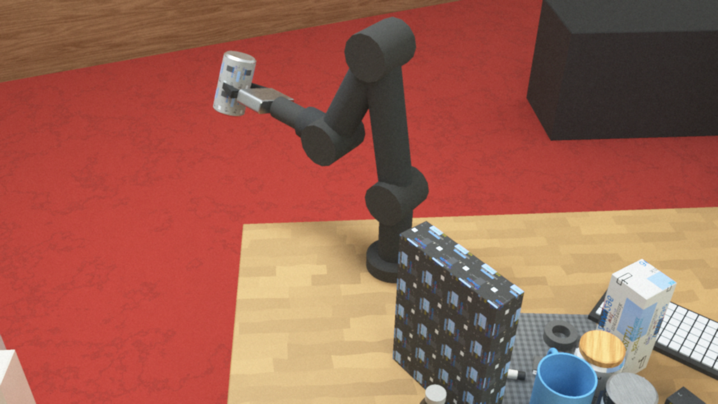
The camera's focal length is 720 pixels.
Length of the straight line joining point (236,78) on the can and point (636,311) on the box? 85.8 cm
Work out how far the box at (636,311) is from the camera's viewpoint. 110.8 cm
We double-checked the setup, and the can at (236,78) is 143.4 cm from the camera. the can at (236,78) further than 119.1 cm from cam yes
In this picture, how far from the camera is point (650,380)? 120.6 cm
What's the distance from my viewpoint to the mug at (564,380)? 115.3 cm
